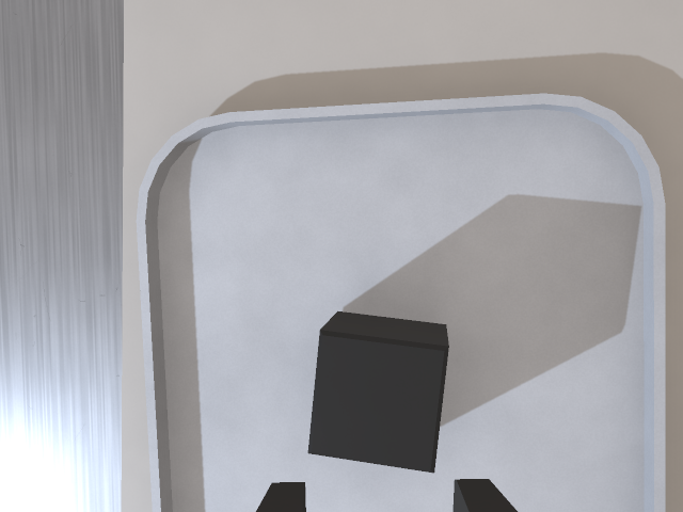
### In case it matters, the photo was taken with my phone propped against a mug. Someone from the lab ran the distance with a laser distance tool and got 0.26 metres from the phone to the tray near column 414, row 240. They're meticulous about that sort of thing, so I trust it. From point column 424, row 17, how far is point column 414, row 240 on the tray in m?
0.091 metres

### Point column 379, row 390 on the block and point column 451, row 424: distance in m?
0.059 metres

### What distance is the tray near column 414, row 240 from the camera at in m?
0.26 metres

